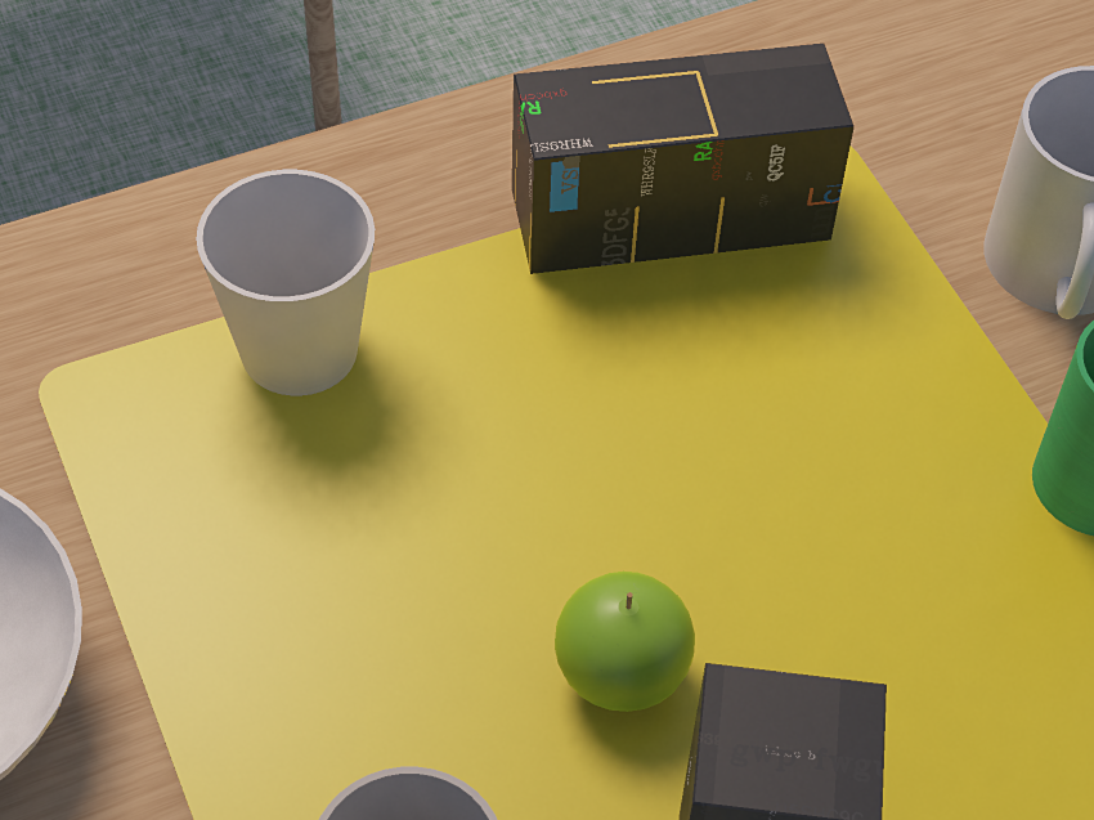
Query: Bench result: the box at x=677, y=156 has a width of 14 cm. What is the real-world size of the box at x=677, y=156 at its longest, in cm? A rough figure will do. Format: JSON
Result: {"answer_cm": 24}
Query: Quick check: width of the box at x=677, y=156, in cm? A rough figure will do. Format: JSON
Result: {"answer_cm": 14}
